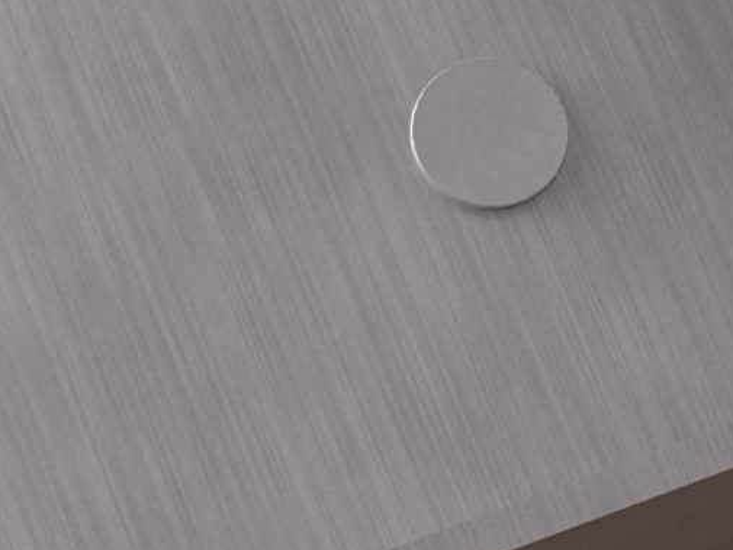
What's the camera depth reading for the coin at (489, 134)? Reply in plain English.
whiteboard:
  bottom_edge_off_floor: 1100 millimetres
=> Close to 658 millimetres.
